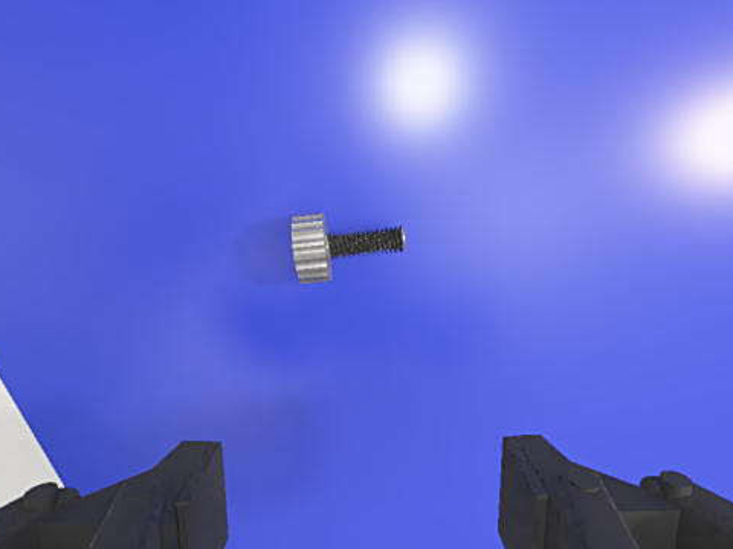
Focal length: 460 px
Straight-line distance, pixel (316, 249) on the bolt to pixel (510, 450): 64 millimeters.
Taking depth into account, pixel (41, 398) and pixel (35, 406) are 3 millimeters apart.
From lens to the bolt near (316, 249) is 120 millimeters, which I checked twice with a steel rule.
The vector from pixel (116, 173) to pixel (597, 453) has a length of 176 millimeters.
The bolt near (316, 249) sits 120 millimeters from the camera.
